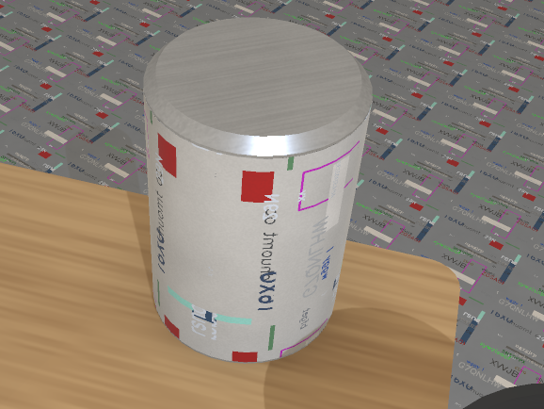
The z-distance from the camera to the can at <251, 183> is 25 cm.
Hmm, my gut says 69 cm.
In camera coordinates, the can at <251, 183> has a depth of 25 cm.
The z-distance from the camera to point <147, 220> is 36 cm.
